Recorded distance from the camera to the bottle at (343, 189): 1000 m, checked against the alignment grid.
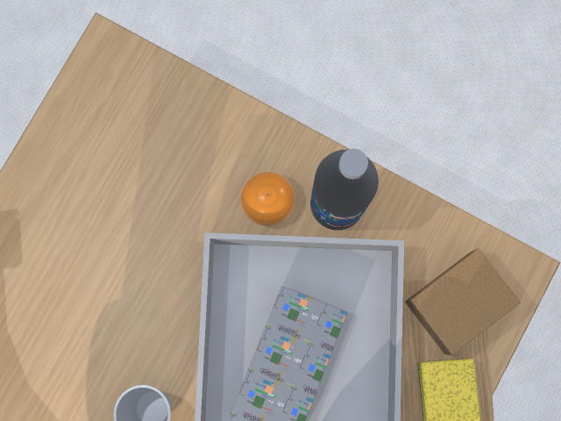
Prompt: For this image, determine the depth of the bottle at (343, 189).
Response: Roughly 1025 millimetres. The 1000 m figure must have the wrong number or unit.

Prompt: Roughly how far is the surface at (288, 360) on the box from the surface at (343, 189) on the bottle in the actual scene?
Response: That's roughly 281 millimetres.

